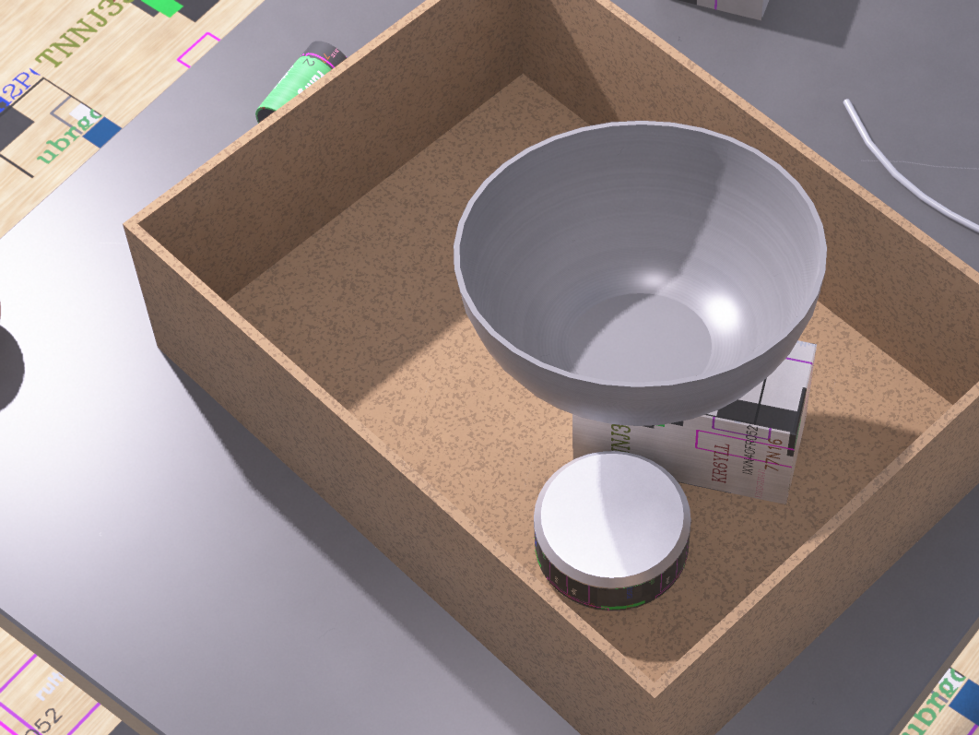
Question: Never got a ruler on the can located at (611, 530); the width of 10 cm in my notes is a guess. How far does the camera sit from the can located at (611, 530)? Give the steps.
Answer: True span ≈ 8.4 cm
Opposite edges: (534, 531), (690, 531)
Apparent span = 690 − 534 = 156 px
Focal length ≈ 2330 px
Distance from the camera = focal length × true span / apparent span = 2330 × 8.4 / 156 = 125.5 cm
